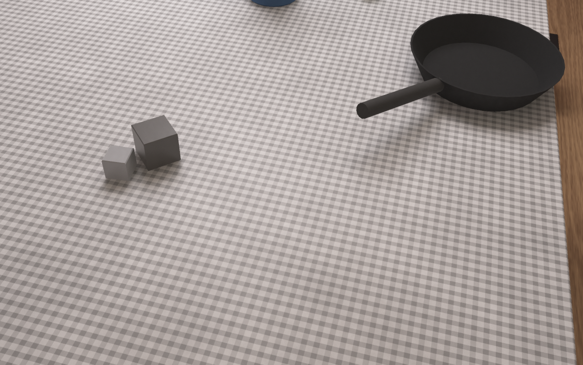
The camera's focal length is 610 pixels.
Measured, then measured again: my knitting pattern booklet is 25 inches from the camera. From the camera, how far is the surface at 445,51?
41 inches.
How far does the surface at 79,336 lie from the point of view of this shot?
25 inches.
